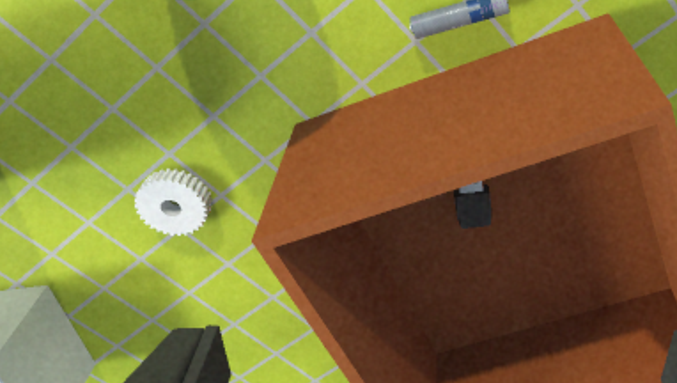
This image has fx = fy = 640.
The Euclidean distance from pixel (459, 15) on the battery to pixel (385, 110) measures 6 centimeters.
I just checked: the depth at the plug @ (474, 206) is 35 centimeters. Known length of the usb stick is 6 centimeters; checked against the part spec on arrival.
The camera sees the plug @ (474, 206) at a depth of 35 centimeters.
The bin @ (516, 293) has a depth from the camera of 40 centimeters.
